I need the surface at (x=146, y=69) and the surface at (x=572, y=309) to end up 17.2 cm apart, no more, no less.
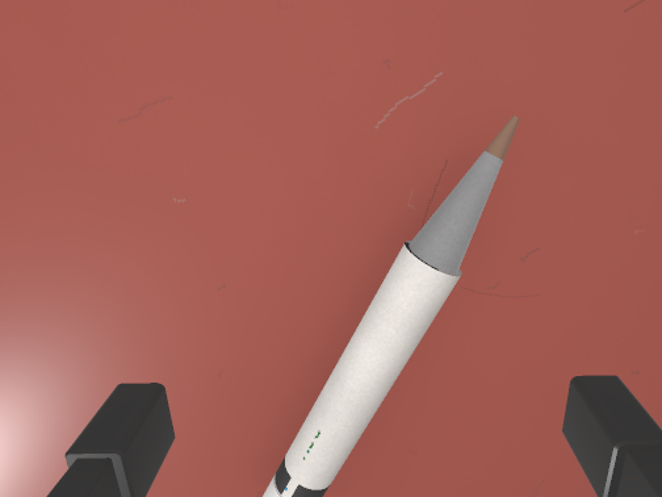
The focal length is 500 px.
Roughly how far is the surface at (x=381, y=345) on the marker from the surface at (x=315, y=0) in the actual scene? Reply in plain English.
The vector from the surface at (x=381, y=345) on the marker to the surface at (x=315, y=0) has a length of 8.8 cm.
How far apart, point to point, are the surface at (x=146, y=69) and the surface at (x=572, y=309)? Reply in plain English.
As the crow flies, the surface at (x=146, y=69) to the surface at (x=572, y=309) is 13.7 cm.
